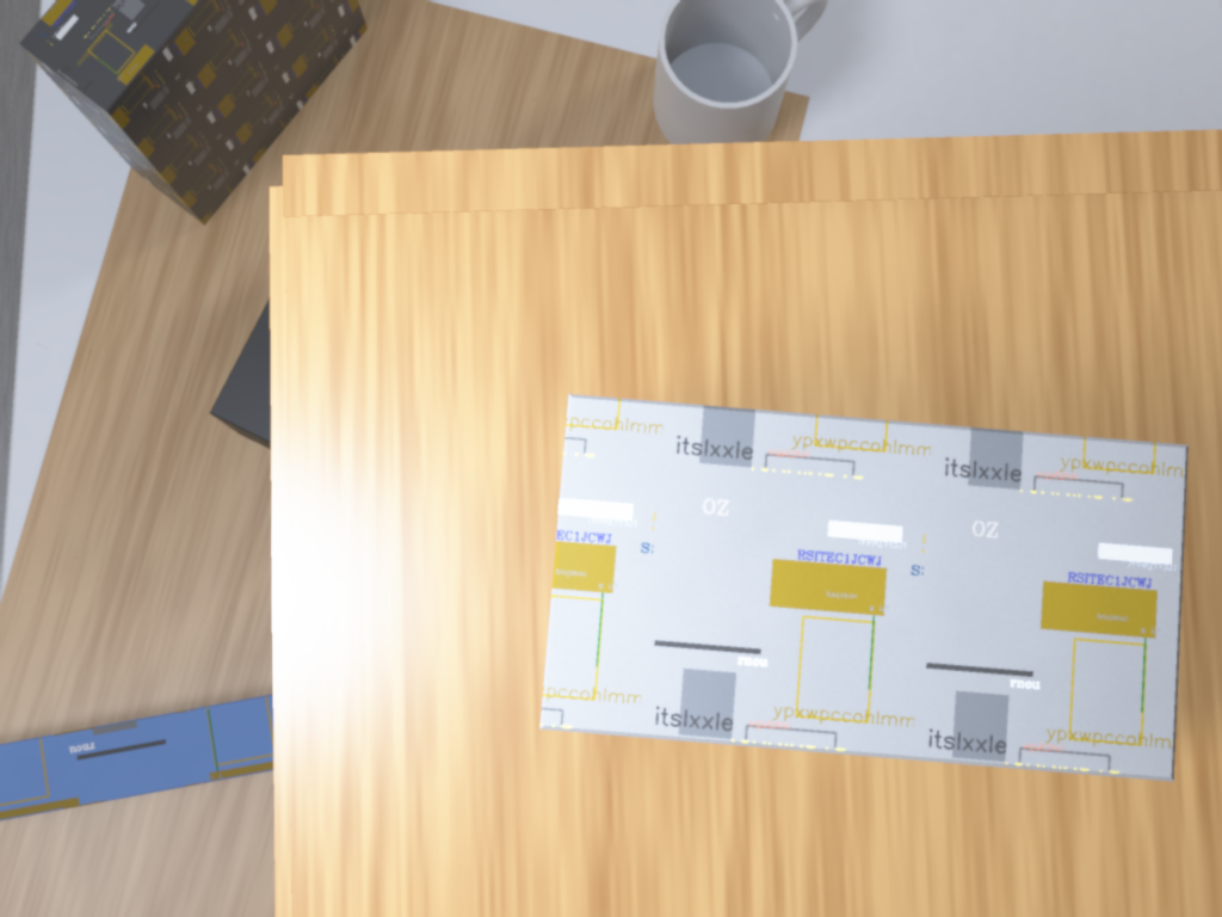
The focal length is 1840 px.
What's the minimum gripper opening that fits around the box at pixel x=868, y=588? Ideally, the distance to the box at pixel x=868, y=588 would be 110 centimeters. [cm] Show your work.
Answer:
Depth ≈ 38.1 cm
Edges: (856, 755), (884, 421)
Size in the image = √((884 − 856)² + (755 − 421)²) = 335 px
Actual size = depth × size in the image / focal length = 38.1 × 335 / 1840 = 6.9 cm
